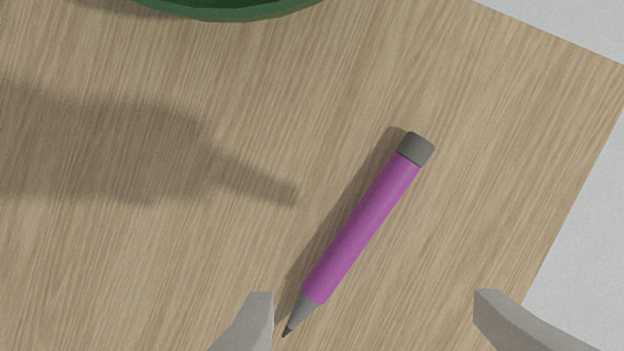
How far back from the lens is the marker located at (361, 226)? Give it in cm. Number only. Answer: 18.5
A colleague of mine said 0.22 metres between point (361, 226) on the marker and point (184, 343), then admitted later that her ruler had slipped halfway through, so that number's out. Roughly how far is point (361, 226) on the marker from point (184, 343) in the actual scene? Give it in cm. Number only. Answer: 12.2
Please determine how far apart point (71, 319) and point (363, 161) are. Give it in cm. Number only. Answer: 18.5
